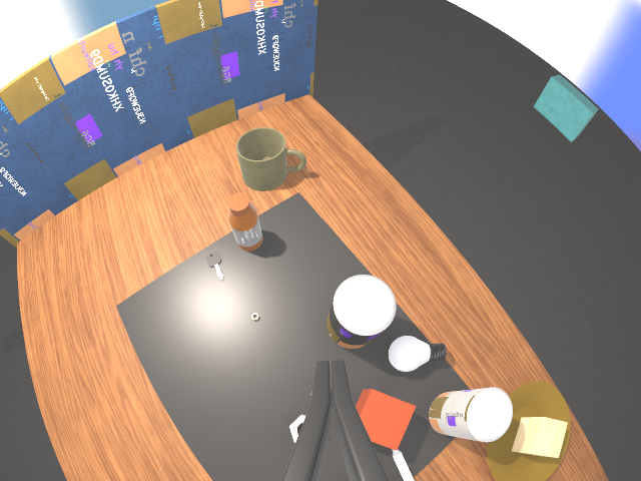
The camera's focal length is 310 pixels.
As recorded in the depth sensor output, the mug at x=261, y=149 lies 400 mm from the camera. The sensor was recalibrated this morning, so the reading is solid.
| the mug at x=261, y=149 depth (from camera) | 400 mm |
